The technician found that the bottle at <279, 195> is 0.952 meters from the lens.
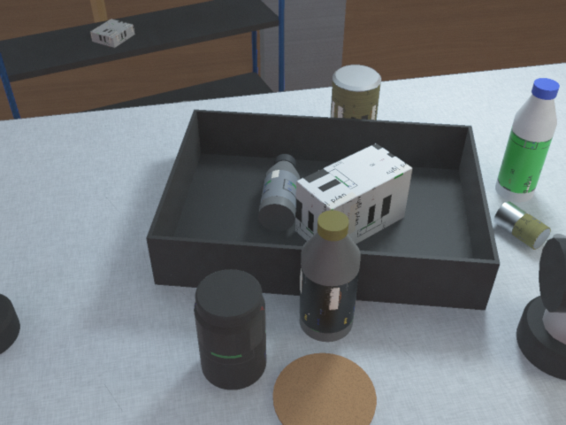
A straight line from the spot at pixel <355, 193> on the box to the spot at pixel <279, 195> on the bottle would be 0.12 meters long.
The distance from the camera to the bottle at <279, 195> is 0.952 meters.
